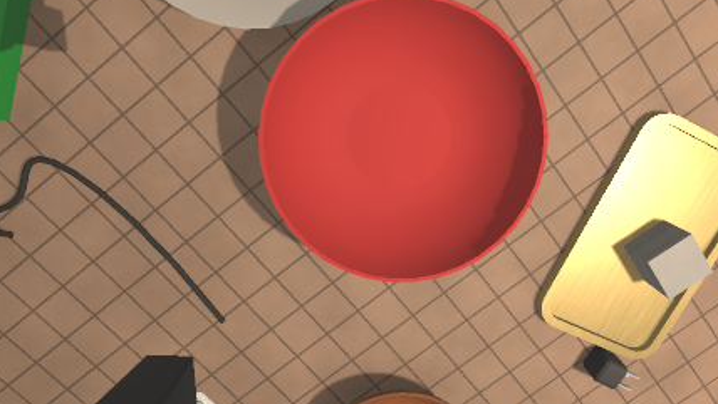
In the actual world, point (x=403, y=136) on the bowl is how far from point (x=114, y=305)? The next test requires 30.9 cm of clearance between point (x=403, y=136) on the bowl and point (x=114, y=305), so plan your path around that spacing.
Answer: 27 cm or so.
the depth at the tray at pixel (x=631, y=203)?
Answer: It's roughly 42.9 cm from the lens.
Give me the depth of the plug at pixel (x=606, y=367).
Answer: About 43.6 cm from the camera.
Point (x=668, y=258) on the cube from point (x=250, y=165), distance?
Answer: Estimated: 33 cm.
